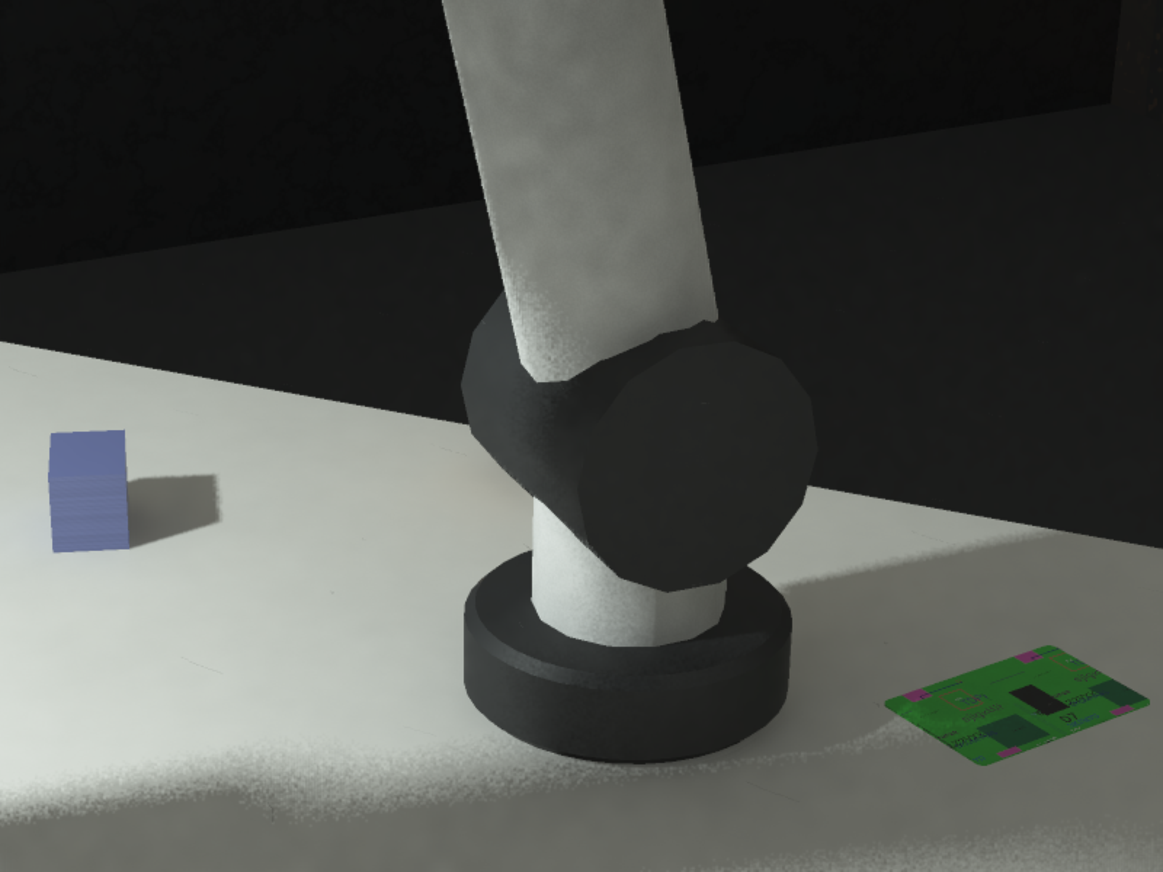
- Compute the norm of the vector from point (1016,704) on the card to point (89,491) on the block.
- Roughly 37.8 cm.
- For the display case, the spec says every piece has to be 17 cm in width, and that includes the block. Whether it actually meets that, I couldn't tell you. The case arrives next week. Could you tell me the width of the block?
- Roughly 3.1 cm.
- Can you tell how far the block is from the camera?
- Roughly 102 cm.
